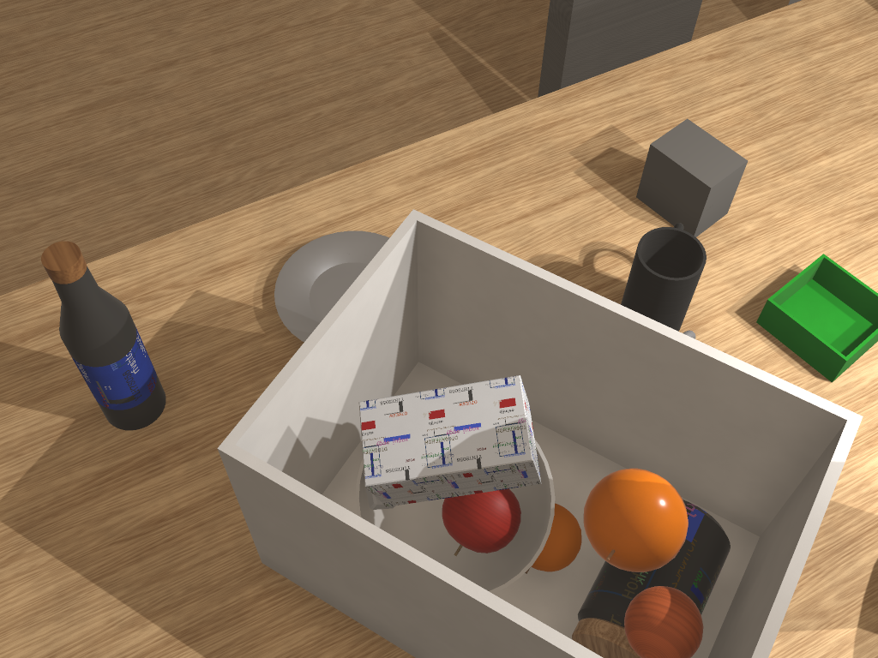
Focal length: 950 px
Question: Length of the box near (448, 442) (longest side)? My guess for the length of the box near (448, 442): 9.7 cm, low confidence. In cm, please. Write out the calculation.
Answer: Depth ≈ 69.5 cm
Edges: (362, 454), (532, 429)
Size in the image = sqrt((532 - 362)^2 + (454 - 429)^2) = 172 px
Real size = depth * size in the image / focal length = 69.5 * 172 / 950 = 12.6 cm
